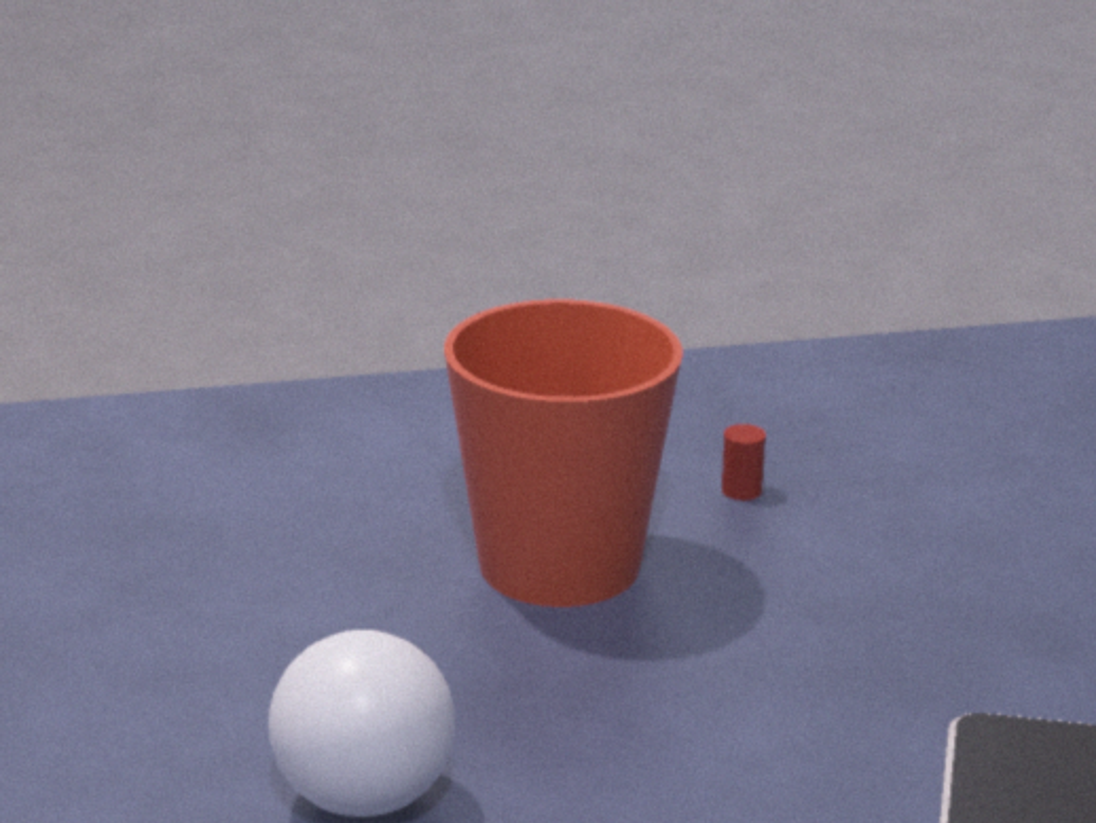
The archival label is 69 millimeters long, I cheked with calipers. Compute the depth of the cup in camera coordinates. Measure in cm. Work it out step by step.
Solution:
True size: about 11.0 cm
Opposite edges: (563, 301), (563, 606)
Size in the image = 606 - 301 = 305 px
Focal length: about 2690 px
Distance = focal length * true size / size in the image = 2690 * 11.0 / 305 = 97.0 cm
